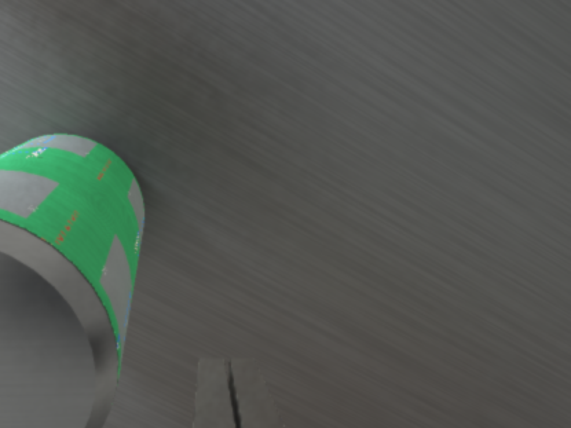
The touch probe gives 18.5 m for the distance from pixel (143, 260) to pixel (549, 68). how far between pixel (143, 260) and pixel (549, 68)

Roughly 18.5 centimeters. The 18.5 m figure must have the wrong number or unit.

